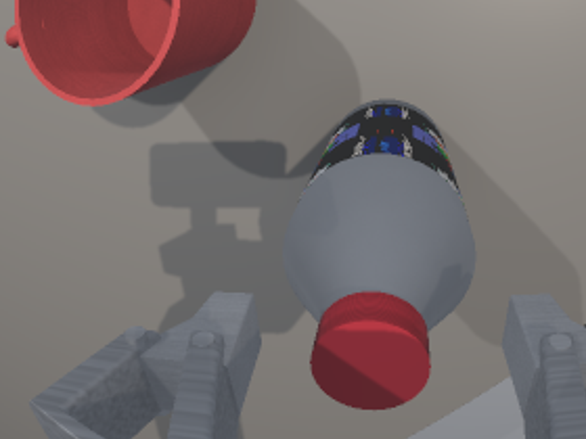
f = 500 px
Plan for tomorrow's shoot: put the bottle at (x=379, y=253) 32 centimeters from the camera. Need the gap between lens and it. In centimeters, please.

About 13.6 centimeters

